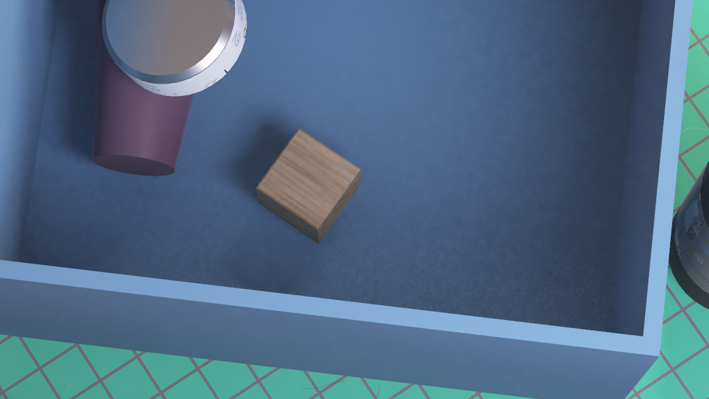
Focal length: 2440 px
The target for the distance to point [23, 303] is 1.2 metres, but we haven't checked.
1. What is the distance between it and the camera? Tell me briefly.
Measured from the camera, point [23, 303] is 1.43 metres away.
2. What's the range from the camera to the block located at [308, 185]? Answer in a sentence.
The camera sees the block located at [308, 185] at a depth of 1.53 metres.
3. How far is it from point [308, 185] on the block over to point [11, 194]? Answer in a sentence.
Going straight from point [308, 185] on the block to point [11, 194] covers 0.18 metres.
